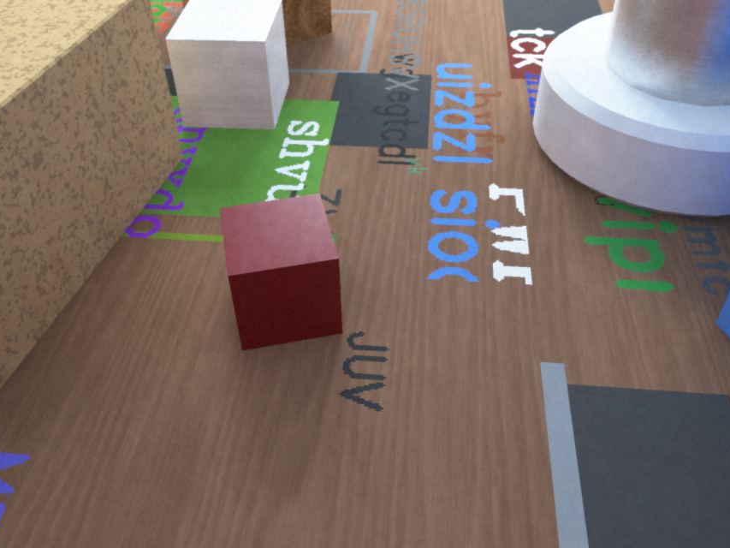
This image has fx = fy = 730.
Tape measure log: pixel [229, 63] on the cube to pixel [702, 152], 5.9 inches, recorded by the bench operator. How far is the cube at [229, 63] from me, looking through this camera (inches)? Roughly 9.7 inches.
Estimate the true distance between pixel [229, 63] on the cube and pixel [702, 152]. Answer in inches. 5.9 inches.
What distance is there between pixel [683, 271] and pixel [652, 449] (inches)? Roughly 2.5 inches.
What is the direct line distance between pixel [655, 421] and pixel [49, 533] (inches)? Roughly 5.3 inches.
